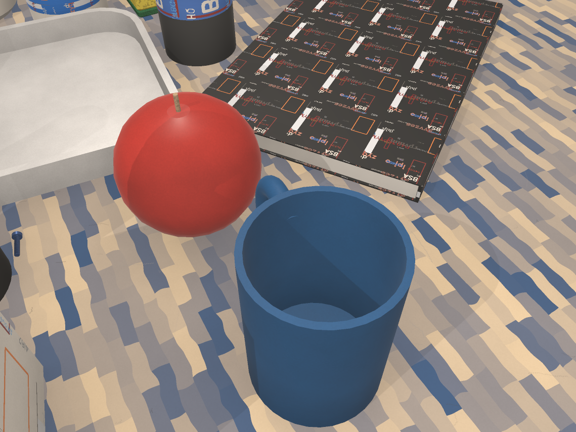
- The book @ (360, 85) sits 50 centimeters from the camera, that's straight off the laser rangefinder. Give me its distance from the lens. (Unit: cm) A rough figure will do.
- 50 centimeters
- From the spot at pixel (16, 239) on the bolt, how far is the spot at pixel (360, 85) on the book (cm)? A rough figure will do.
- around 33 centimeters
